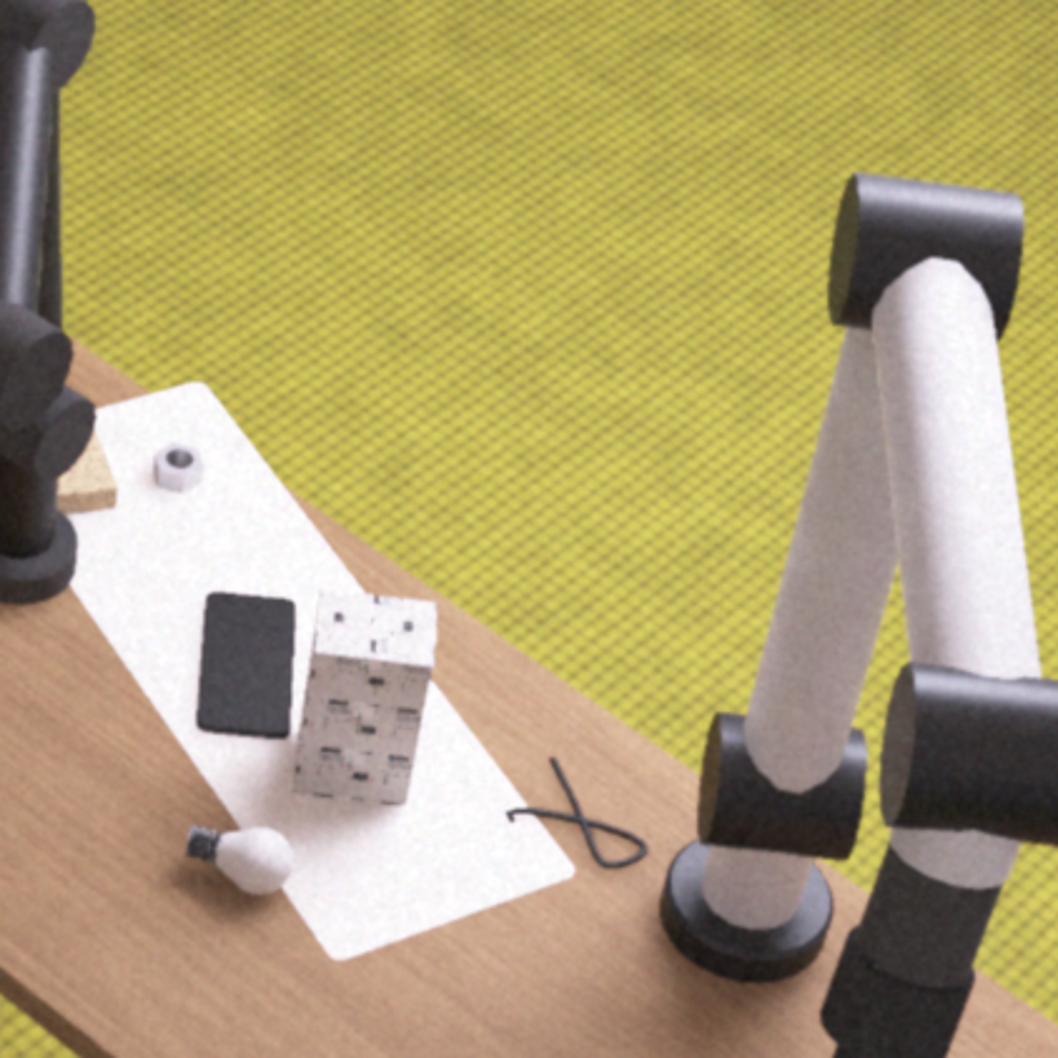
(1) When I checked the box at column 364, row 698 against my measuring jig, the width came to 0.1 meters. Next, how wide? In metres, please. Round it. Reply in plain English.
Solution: 0.1 meters
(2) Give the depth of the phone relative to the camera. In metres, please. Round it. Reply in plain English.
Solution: The depth is 3.2 meters.
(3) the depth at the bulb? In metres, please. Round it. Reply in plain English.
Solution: It's 3 meters away.
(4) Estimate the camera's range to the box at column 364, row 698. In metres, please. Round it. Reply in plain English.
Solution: It's 3 meters away.
